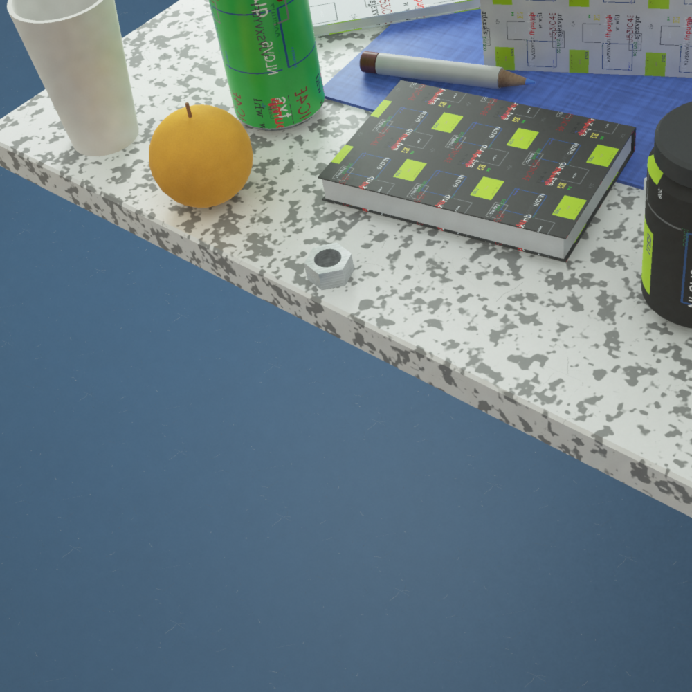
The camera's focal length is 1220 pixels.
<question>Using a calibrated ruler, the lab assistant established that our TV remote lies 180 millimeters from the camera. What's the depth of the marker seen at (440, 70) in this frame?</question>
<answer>868 millimeters</answer>
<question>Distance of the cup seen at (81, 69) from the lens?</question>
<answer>817 millimeters</answer>
